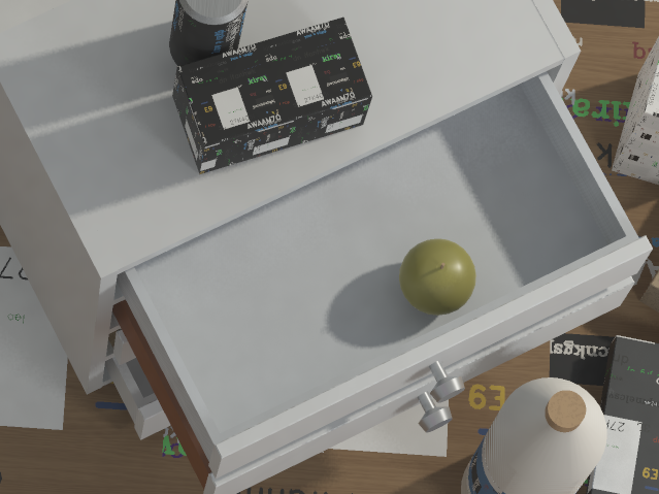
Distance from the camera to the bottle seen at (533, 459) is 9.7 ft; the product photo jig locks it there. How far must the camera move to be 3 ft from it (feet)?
That comes to 6.7 ft.
